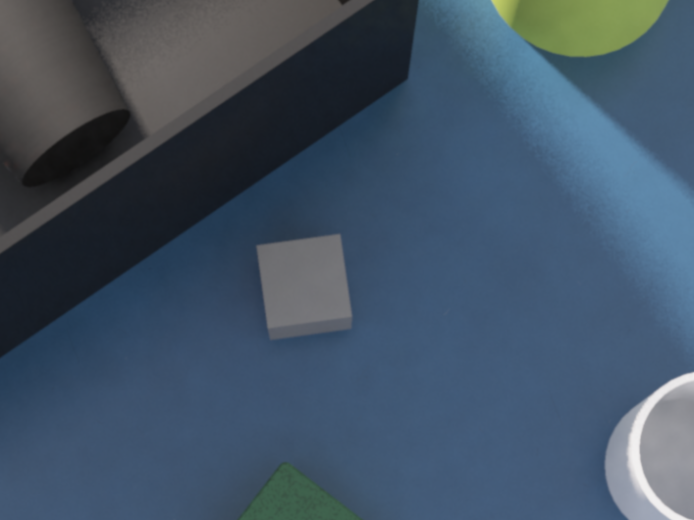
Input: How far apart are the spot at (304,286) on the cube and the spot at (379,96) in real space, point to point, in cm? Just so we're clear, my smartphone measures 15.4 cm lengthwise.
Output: 10.8
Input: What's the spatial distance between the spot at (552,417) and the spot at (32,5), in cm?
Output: 30
